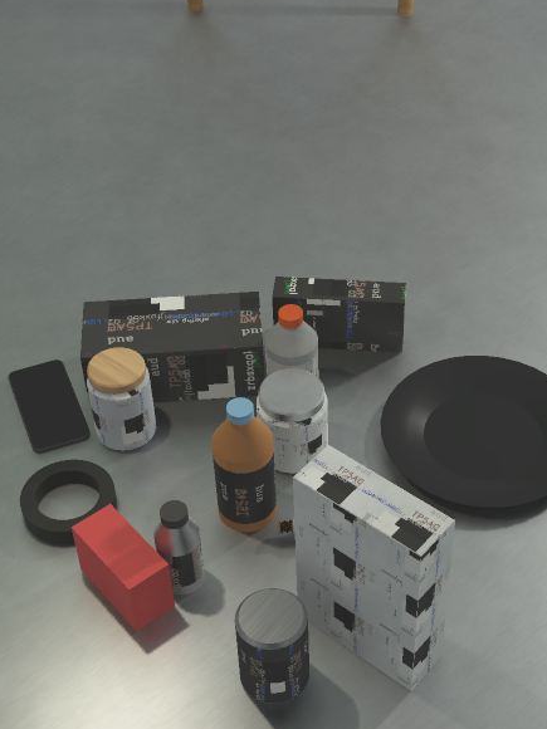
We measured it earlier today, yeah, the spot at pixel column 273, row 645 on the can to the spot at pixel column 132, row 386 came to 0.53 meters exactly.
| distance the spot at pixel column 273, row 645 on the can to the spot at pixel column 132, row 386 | 0.53 meters |
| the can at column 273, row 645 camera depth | 1.72 meters |
